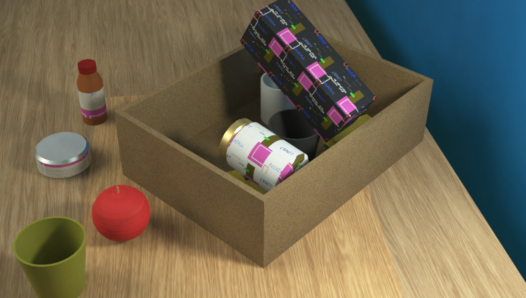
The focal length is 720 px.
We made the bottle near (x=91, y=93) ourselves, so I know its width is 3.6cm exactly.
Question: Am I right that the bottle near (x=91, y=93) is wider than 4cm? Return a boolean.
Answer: False

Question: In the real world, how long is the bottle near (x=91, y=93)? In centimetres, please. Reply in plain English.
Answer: 10cm end to end.

